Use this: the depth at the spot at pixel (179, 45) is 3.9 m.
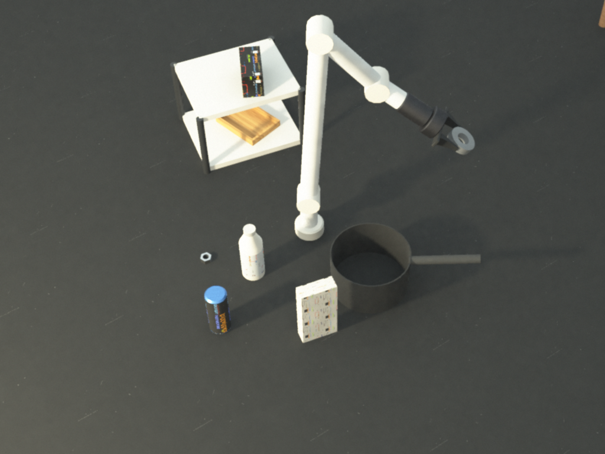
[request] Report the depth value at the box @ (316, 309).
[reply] 2.89 m from the camera.
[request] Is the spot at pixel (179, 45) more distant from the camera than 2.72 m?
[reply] Yes
